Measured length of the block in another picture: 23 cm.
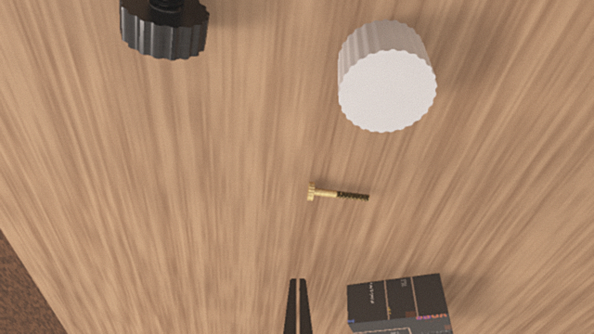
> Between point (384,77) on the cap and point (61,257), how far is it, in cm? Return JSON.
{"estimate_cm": 25.1}
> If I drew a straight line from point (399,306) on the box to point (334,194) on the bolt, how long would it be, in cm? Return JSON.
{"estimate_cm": 9.6}
